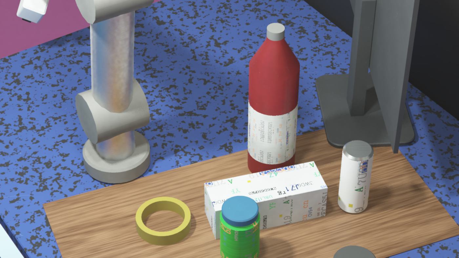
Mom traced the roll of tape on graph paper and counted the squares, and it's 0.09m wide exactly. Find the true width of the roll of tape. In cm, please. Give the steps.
Physical size ≈ 9.0 cm (as stated)
No estimate is needed, so the answer is 9.0 cm.
